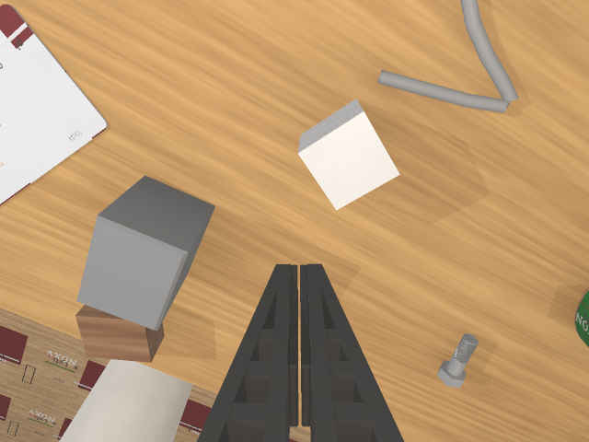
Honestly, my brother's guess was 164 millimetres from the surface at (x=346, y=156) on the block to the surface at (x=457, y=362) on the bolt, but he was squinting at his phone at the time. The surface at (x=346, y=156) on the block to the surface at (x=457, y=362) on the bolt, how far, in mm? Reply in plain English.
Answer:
137 millimetres or so.
